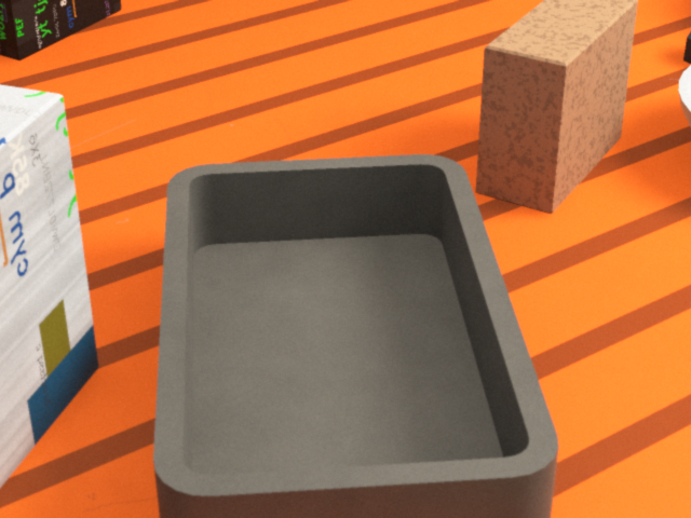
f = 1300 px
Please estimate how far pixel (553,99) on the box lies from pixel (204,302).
12.4 centimetres
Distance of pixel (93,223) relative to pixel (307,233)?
7.1 centimetres
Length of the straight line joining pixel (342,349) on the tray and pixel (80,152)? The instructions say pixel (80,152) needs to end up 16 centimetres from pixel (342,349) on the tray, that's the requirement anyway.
15.2 centimetres
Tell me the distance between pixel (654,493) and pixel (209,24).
31.9 centimetres
